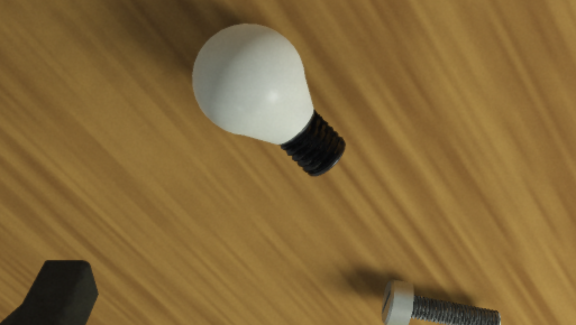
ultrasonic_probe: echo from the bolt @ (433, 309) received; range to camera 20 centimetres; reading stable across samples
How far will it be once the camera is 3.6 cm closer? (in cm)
16.4 cm
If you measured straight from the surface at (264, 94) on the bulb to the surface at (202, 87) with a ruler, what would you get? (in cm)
1.4 cm
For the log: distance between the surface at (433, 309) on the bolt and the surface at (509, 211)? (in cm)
4 cm
